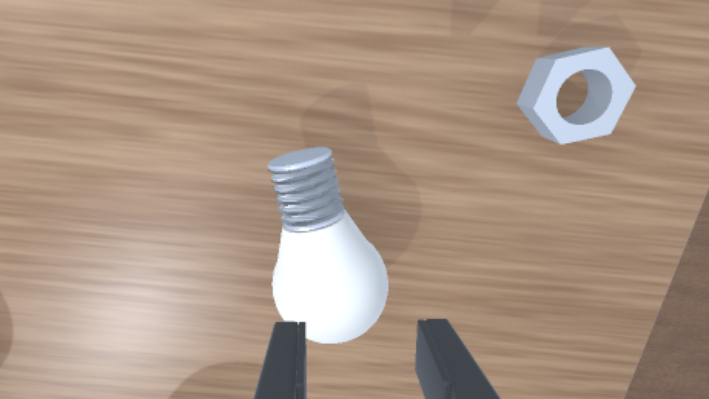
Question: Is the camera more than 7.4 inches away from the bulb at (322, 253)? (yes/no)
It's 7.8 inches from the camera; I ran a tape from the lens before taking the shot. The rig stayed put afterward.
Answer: yes

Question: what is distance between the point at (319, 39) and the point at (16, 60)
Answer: Straight line: 5.7 inches.

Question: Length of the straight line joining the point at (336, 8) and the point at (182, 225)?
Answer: It comes to 5.3 inches.

